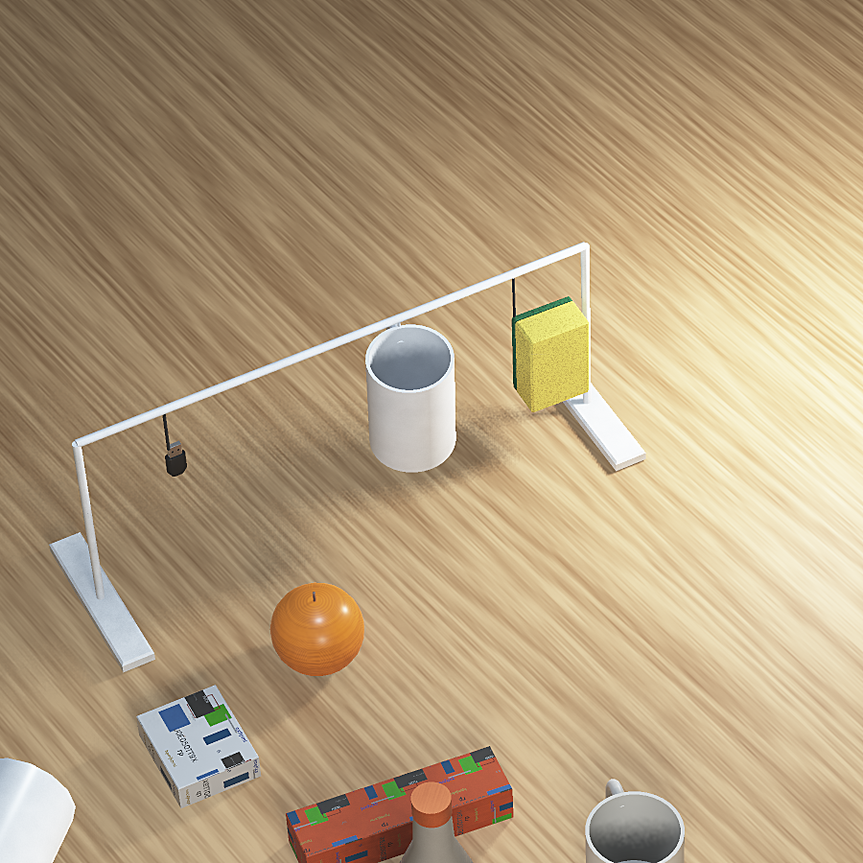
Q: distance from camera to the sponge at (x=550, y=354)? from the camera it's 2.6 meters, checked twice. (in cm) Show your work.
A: Distance = 260.0 cm (as stated)
So the depth is 260.0 cm.
